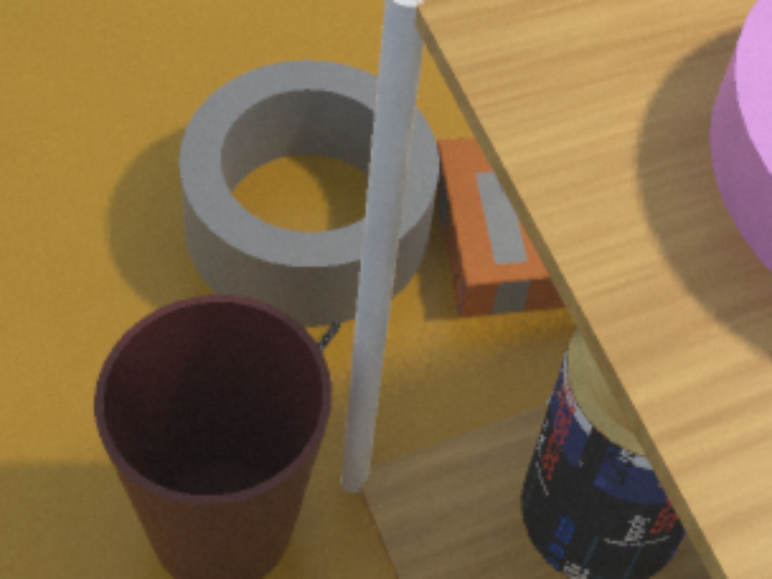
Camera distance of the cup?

56.7cm

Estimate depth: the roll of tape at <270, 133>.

66.4cm

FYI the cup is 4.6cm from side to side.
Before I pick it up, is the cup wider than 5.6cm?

Nope

